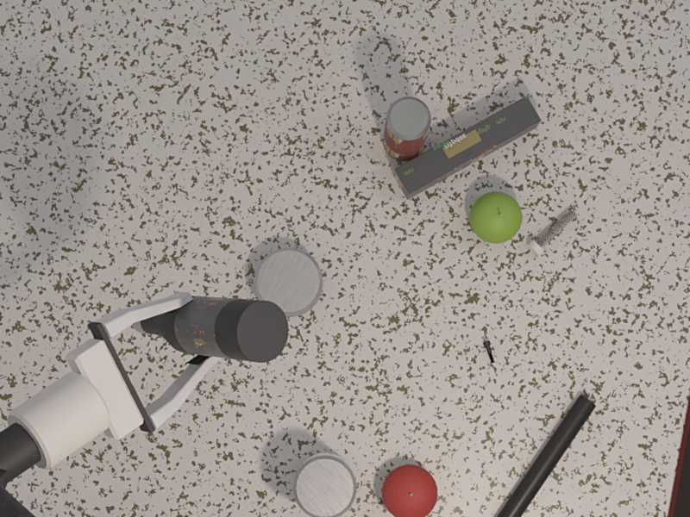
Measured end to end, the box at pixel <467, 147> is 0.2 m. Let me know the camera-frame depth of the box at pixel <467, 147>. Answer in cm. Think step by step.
Real span ~ 20.0 cm, as given
Opposite edges: (399, 185), (535, 109)
Apparent span = sqrt((535 - 399)**2 + (185 - 109)**2) = 156 px
Focal length ~ 1280 px
Distance = focal length * real span / apparent span = 1280 * 20.0 / 156 = 164.1 cm
